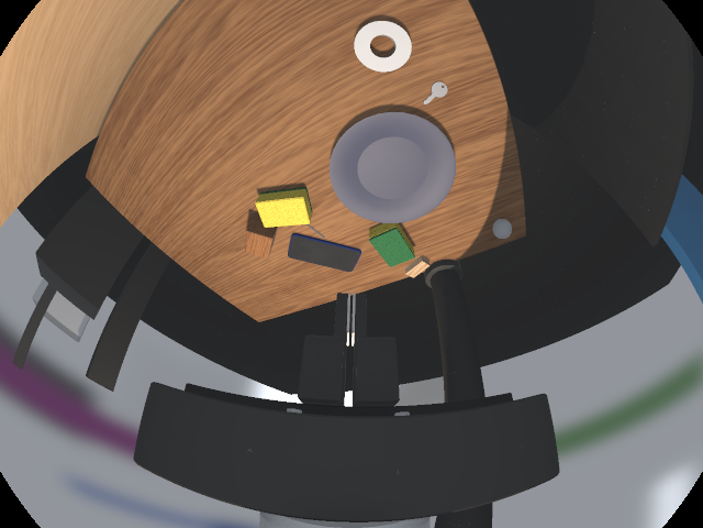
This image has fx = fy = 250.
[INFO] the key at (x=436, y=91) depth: 28 centimeters
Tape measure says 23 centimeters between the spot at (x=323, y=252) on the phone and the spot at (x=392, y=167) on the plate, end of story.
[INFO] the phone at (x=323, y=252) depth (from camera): 53 centimeters
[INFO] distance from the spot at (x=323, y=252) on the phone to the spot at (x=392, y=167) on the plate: 23 centimeters
